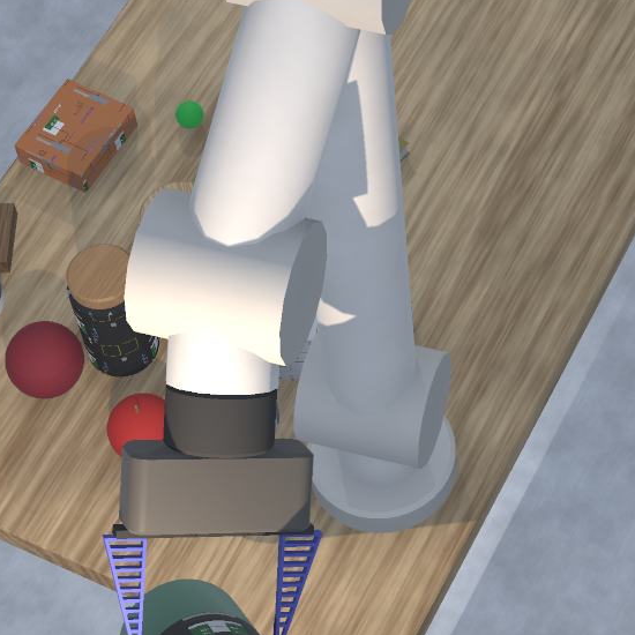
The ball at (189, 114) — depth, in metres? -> 2.17
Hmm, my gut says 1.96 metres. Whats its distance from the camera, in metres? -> 2.17
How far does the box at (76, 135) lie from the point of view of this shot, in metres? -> 2.15
